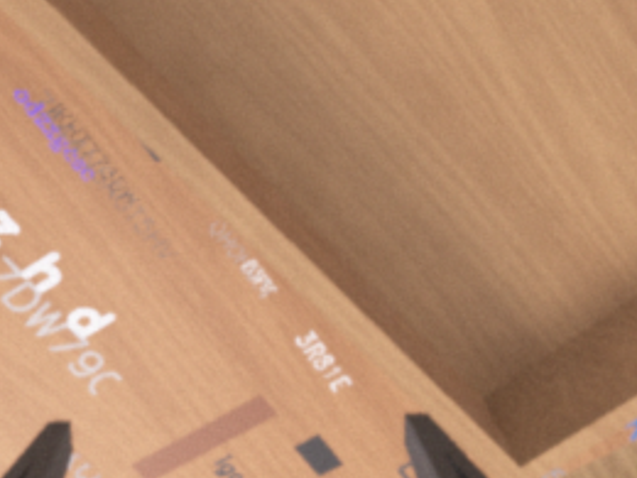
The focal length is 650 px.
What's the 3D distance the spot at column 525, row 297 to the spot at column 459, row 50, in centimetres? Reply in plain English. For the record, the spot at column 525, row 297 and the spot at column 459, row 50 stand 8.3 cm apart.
From what you told me, 8.3 cm.
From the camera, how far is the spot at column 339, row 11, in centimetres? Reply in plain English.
15.9 cm from the camera.
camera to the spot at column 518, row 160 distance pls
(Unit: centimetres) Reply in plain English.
18.9 cm from the camera.
